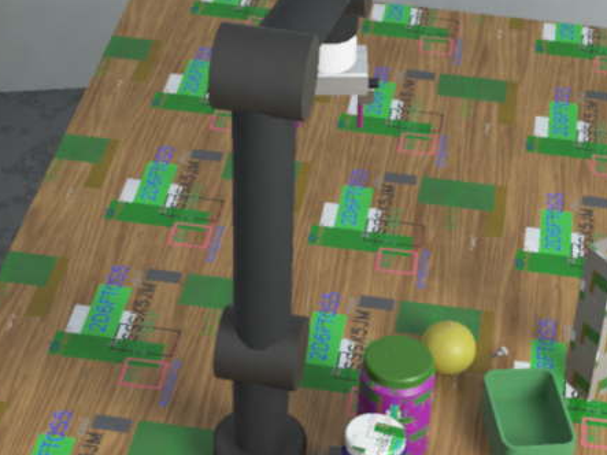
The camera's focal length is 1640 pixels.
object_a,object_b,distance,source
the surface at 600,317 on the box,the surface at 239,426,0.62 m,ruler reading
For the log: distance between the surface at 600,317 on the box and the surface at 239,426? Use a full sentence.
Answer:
The vector from the surface at 600,317 on the box to the surface at 239,426 has a length of 0.62 m.
